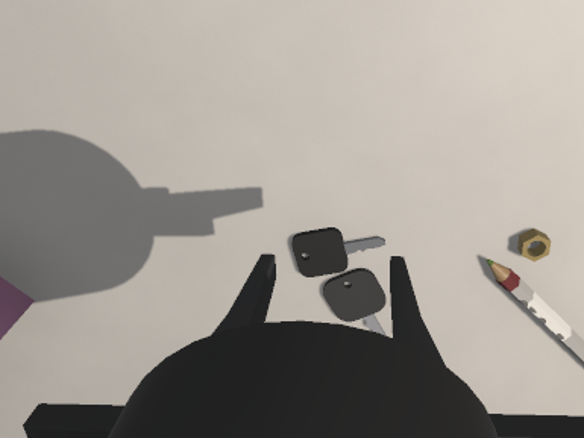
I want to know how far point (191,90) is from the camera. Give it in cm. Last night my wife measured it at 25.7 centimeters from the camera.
25.7 centimeters
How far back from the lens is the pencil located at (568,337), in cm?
30.1 centimeters
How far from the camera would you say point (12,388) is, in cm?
37.8 centimeters
